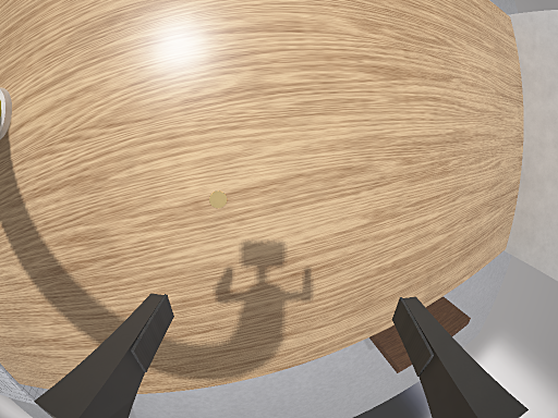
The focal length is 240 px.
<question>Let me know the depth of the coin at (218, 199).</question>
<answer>approx. 329 millimetres</answer>
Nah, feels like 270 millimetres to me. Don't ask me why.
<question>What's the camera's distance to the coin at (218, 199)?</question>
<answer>approx. 329 millimetres</answer>
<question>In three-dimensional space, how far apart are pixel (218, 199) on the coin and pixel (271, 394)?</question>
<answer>approx. 2579 millimetres</answer>
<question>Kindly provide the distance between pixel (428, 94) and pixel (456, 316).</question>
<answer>approx. 1697 millimetres</answer>
